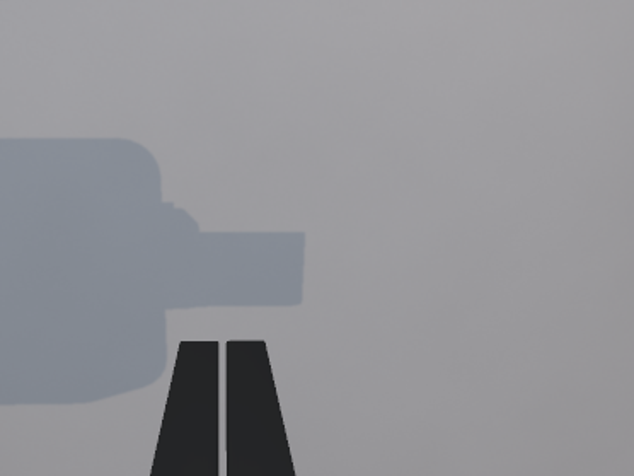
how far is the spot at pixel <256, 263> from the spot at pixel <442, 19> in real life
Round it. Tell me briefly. Straight line: 0.07 m.
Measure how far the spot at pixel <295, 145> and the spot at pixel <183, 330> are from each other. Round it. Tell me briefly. Roughly 0.05 m.
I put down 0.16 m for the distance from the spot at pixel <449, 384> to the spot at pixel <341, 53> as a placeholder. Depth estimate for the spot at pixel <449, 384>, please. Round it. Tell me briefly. 0.19 m.
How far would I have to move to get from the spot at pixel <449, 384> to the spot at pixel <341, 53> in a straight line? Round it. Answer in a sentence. I'd say 0.09 m.
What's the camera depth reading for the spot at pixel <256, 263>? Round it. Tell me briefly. Close to 0.17 m.
